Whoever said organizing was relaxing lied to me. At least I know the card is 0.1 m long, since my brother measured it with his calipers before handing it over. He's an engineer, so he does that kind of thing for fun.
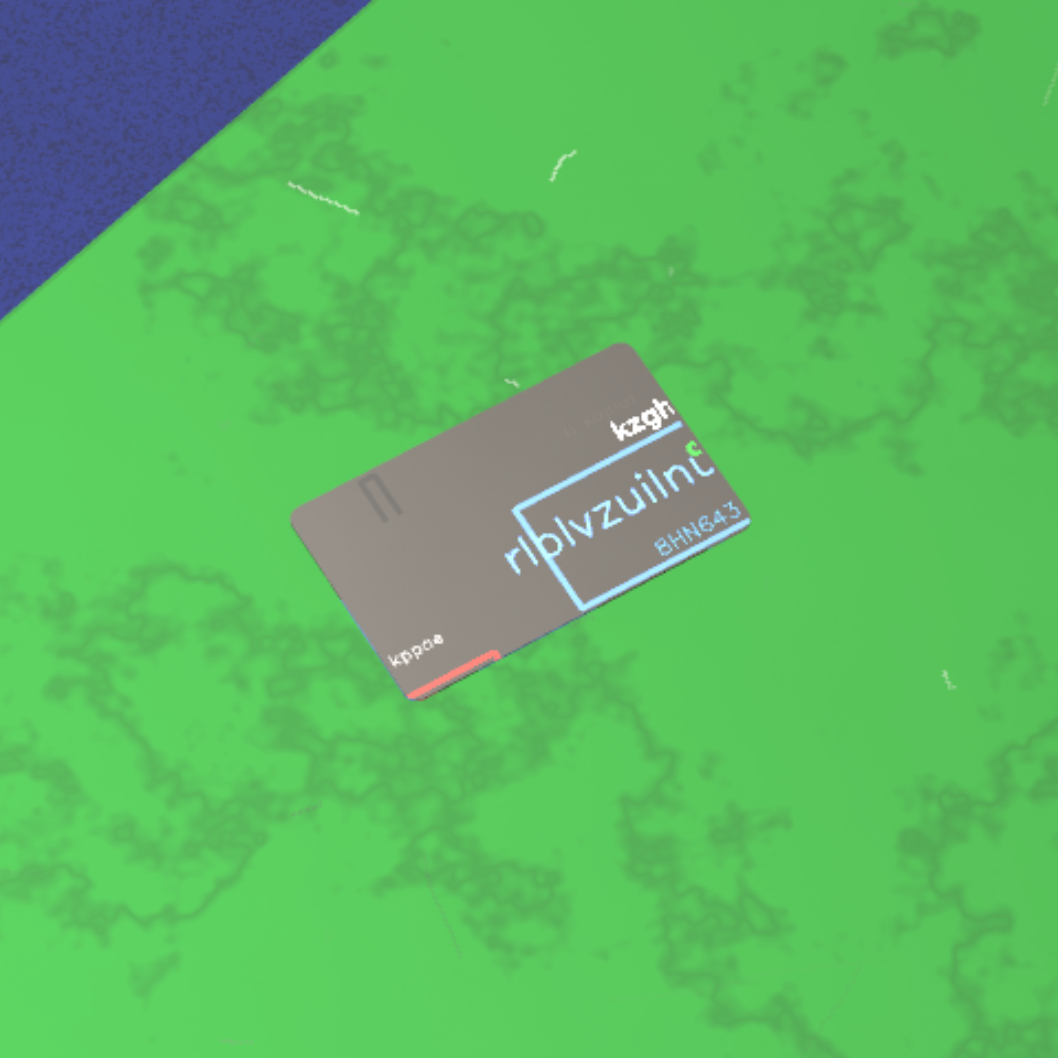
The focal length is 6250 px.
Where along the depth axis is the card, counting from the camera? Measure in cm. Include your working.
Physical size = 10.0 cm (as stated)
Edge pixels: (348, 609), (690, 429)
Size in the image = √((690 - 348)² + (609 - 429)²) = 386 px
Distance from the camera = focal length × physical size / size in the image = 6250 × 10.0 / 386 = 161.9 cm
